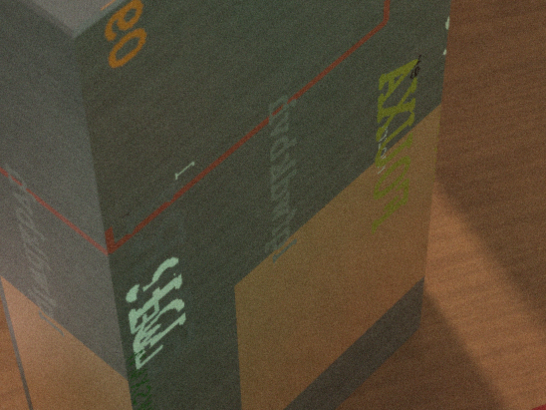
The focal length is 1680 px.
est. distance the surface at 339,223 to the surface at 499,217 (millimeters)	110
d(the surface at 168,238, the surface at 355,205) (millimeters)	68
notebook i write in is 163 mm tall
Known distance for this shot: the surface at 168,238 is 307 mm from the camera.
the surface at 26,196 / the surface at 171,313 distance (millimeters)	40
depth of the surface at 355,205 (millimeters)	363
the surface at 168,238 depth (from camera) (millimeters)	307
